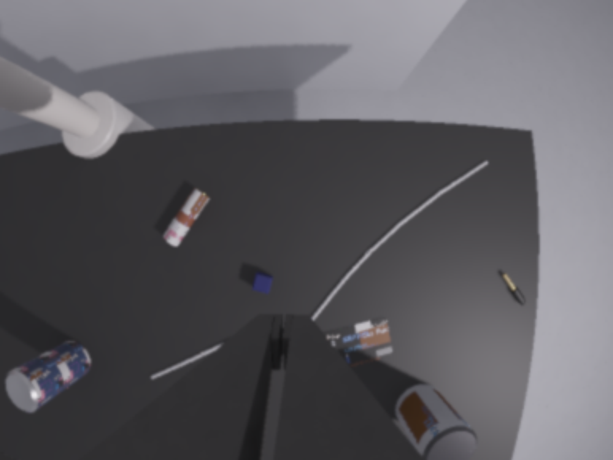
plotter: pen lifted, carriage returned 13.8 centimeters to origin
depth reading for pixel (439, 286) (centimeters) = 42.3
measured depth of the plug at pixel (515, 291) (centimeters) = 41.7
